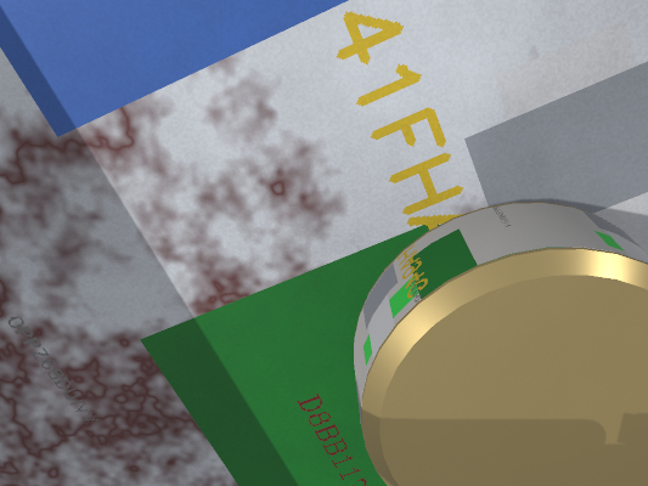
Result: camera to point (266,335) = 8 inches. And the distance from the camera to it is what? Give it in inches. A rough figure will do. 8 inches.
